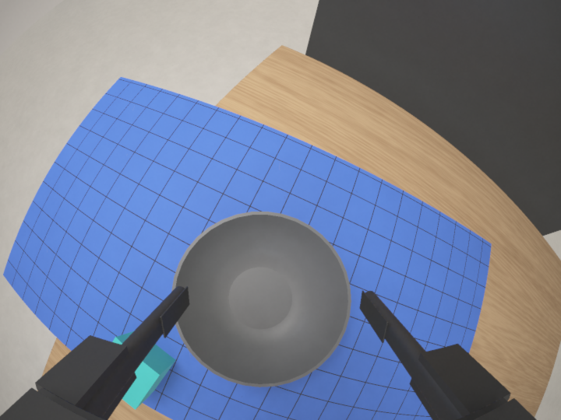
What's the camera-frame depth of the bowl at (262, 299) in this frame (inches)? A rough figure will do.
About 9 inches
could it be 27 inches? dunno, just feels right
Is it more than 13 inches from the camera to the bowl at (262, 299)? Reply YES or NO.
NO
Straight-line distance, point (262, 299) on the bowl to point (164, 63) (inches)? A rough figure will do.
About 67 inches
